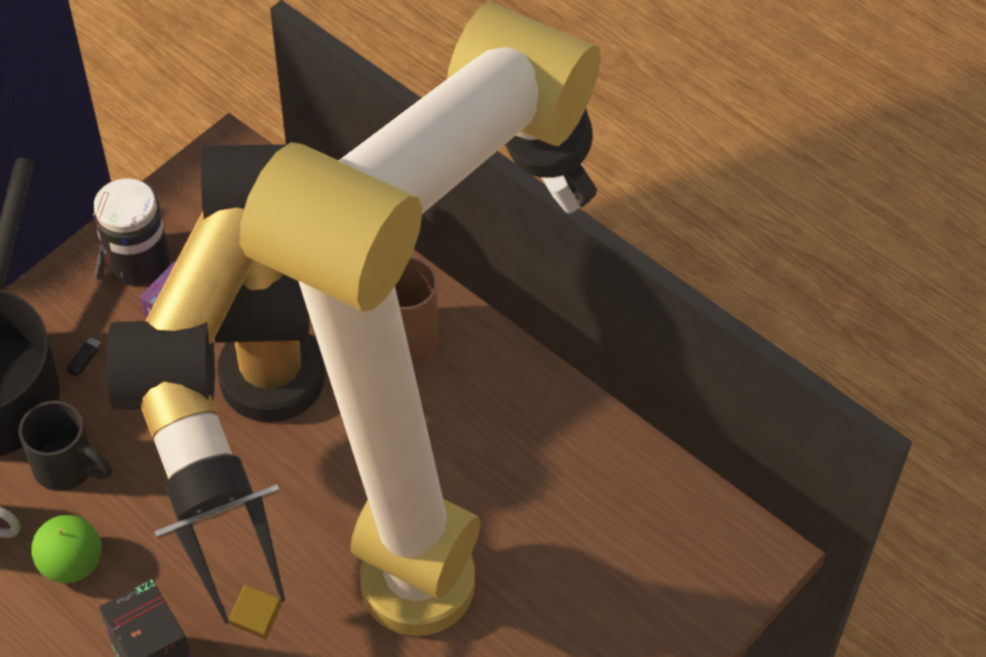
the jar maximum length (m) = 0.13
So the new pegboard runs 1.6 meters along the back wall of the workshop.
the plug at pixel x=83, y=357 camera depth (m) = 2.28
